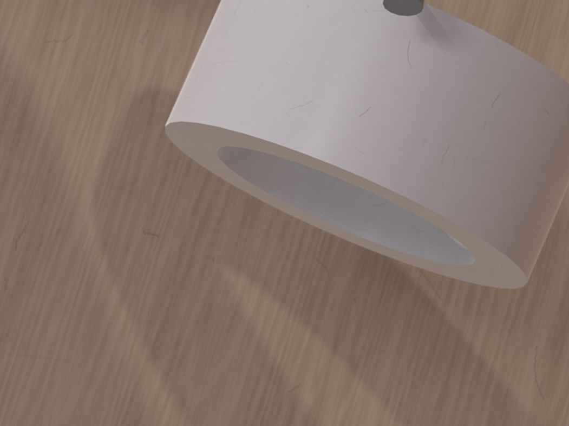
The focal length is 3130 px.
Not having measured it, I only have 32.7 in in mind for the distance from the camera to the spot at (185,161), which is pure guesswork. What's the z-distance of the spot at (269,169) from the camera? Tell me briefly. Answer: Relative to the camera, the spot at (269,169) sits at a depth of 34.5 in.
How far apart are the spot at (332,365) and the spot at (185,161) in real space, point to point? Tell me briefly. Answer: The spot at (332,365) and the spot at (185,161) are 3.2 in apart.
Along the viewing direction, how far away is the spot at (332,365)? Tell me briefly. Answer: The range from the camera to the spot at (332,365) is 38.2 in.
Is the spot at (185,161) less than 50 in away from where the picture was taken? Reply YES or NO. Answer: YES
